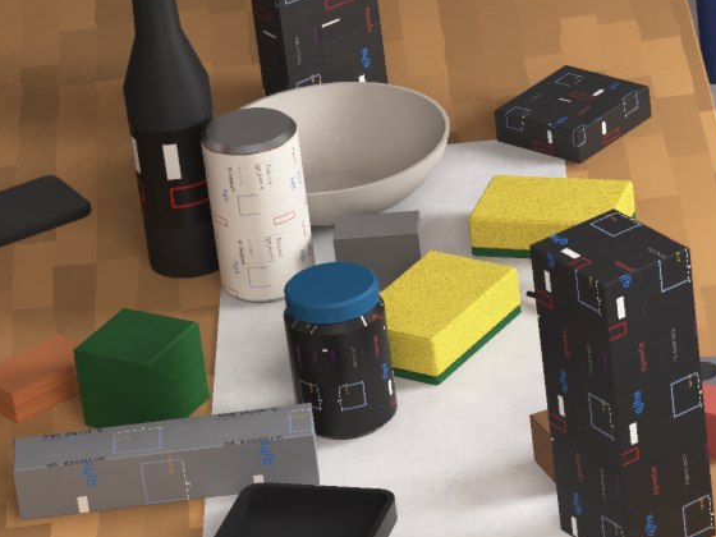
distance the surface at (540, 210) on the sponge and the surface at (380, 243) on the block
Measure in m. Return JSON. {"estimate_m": 0.12}
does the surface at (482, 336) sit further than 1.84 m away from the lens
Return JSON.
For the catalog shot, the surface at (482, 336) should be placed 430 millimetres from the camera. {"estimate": true}
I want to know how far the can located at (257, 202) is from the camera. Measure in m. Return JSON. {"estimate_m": 3.25}
